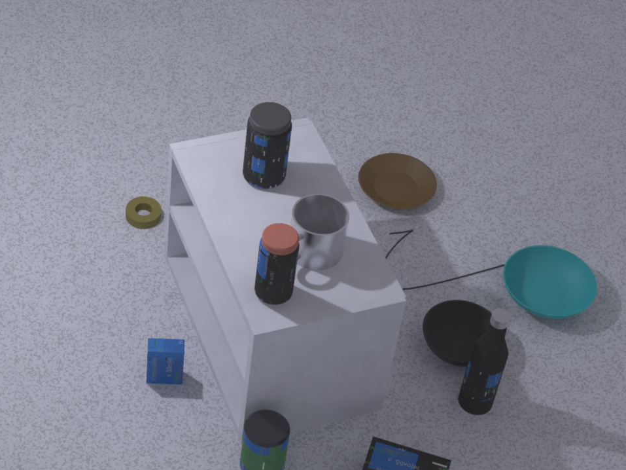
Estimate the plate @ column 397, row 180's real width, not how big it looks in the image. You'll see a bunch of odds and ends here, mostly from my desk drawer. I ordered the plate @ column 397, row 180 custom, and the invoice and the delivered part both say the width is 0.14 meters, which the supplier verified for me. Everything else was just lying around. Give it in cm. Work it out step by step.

True size: about 14.0 cm (from the question)
So the width is 14.0 cm.
